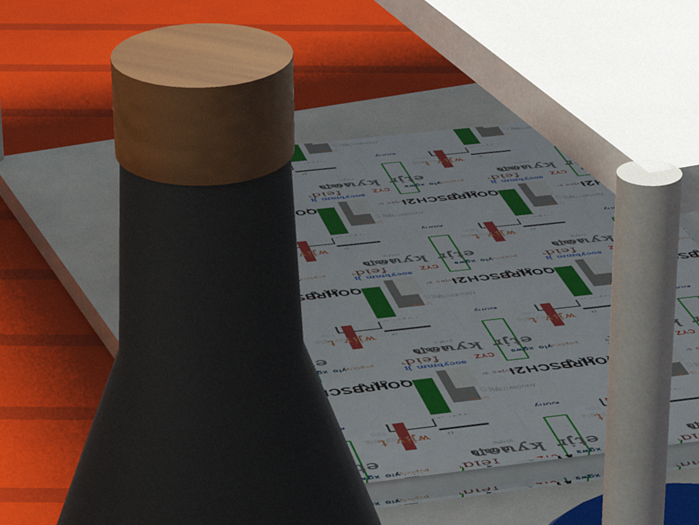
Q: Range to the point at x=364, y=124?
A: 38.6 in
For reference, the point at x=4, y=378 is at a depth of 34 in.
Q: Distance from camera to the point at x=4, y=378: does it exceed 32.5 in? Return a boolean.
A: true
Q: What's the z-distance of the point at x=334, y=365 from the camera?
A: 32.5 in
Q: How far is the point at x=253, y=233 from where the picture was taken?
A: 17.5 in
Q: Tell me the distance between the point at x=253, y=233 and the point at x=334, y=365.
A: 15 in
